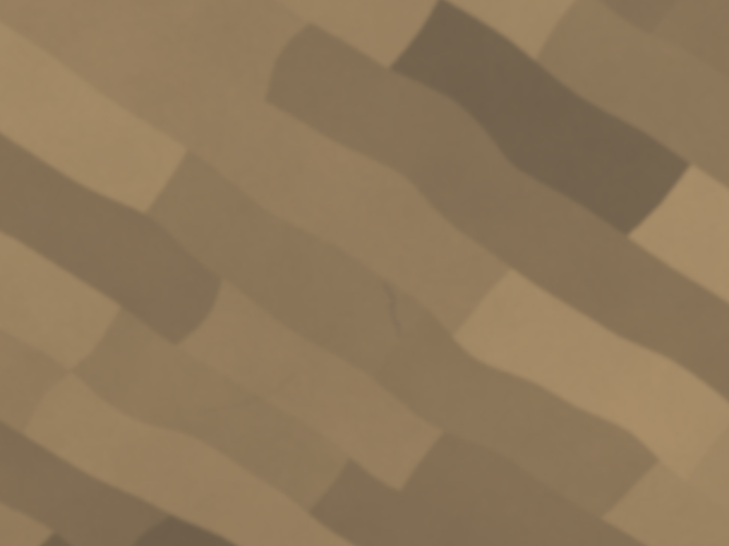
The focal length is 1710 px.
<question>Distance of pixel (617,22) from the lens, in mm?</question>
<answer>226</answer>
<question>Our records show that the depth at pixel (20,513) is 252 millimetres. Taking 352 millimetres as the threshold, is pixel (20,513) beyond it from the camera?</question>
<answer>No</answer>
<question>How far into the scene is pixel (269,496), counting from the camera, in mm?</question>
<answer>251</answer>
